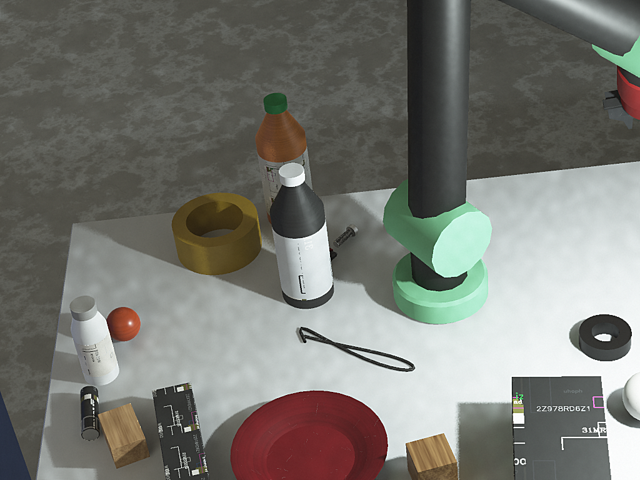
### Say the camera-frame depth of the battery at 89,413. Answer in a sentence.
The battery at 89,413 is at a depth of 1.6 m.

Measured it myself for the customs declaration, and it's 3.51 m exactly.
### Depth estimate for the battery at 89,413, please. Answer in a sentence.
The scene depth at the battery at 89,413 is 3.51 m.

